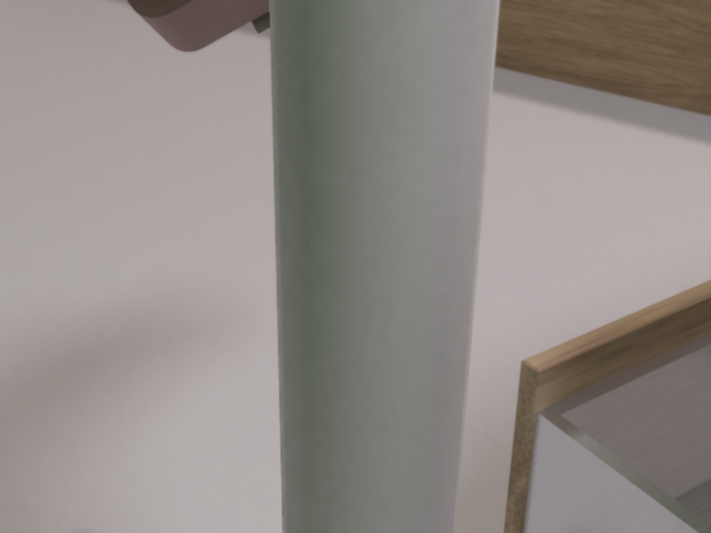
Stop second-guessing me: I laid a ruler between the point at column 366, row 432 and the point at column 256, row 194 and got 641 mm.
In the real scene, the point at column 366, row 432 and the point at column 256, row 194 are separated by 641 mm, point to point.
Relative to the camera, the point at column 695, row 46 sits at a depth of 1019 mm.
